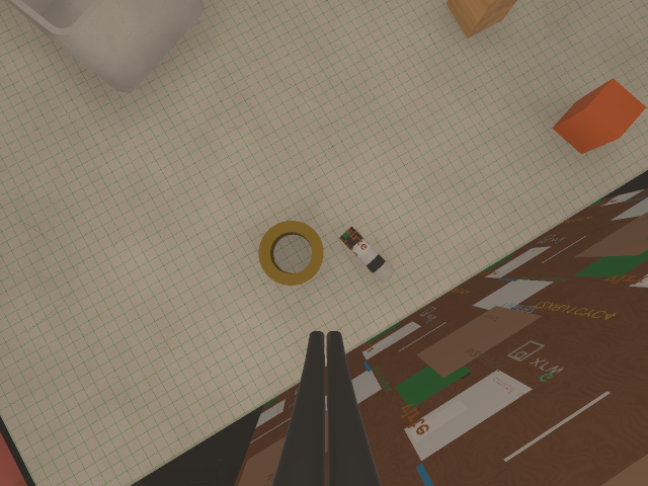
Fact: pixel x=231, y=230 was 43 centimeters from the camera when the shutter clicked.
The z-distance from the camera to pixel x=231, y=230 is 43 centimeters.
